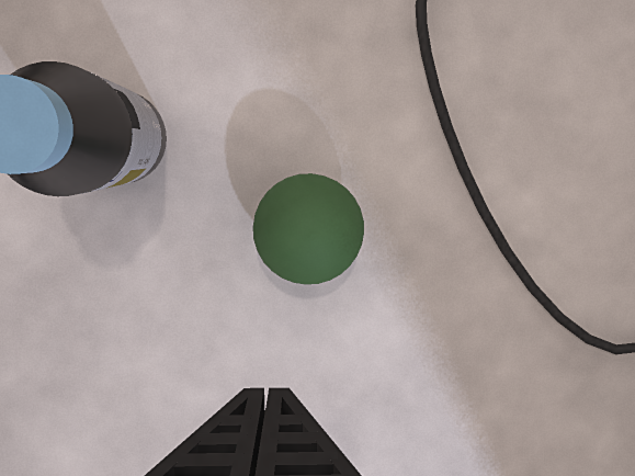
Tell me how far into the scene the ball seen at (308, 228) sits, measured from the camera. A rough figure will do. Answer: 0.26 metres
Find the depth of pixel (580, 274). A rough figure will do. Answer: 0.33 metres
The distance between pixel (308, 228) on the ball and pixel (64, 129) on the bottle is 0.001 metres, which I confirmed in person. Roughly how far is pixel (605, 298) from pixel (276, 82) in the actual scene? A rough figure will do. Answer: 0.23 metres
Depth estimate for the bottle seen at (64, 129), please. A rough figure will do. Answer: 0.18 metres
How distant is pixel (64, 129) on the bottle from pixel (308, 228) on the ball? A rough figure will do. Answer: About 0.11 metres, going by the photo. Is 0.001 metres a typo?
